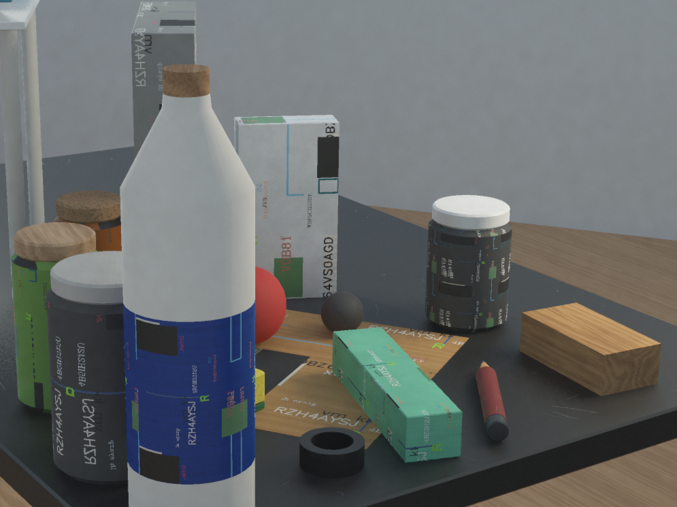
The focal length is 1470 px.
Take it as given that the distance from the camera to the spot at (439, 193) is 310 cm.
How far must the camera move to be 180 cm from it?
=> 130 cm.
